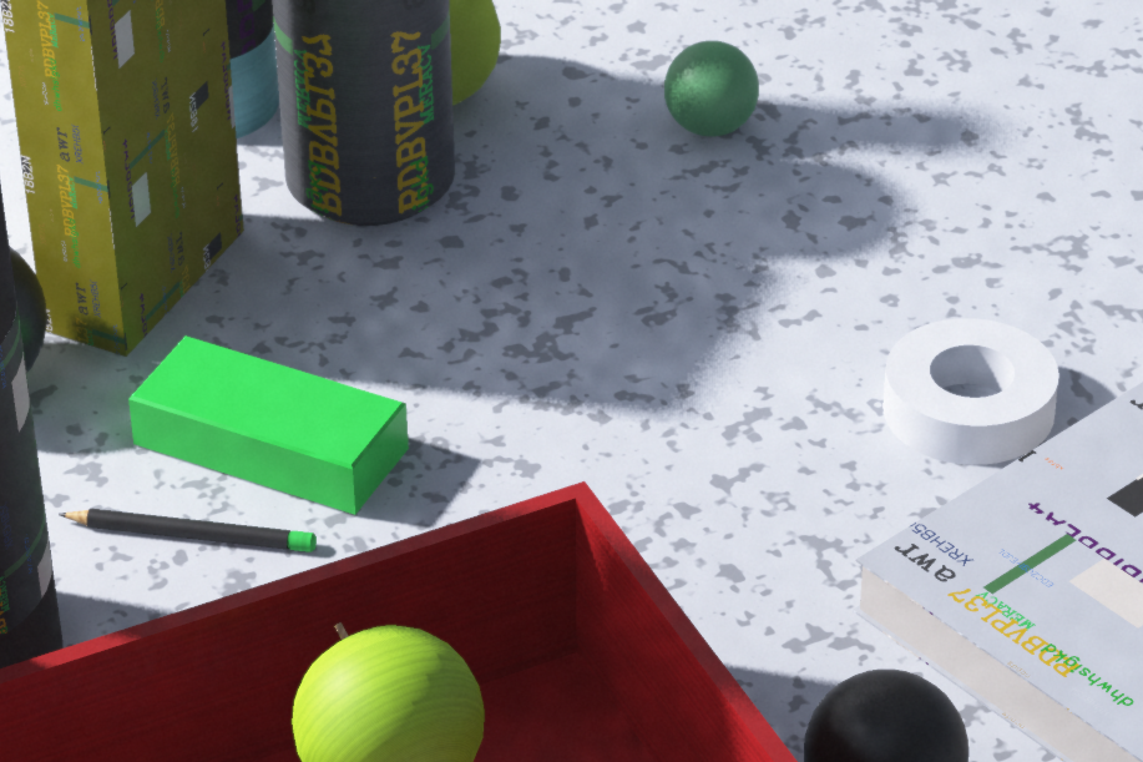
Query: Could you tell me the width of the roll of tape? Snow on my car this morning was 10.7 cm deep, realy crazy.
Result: 6.4 cm
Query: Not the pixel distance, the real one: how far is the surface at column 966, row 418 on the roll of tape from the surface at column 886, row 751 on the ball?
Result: 21.1 cm
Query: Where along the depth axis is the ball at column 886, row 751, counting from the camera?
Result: 119.5 cm
